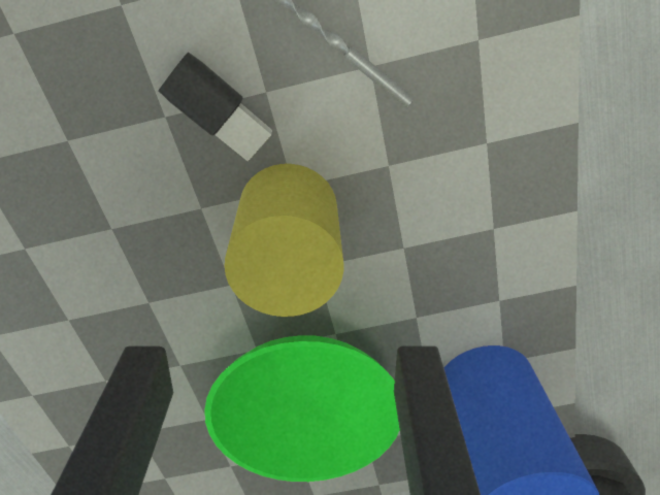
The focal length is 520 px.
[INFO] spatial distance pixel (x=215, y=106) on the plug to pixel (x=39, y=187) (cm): 9
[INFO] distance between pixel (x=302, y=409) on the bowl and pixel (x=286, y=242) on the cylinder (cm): 14.1
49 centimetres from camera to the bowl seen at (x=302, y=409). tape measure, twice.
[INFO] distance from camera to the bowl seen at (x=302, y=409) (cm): 49
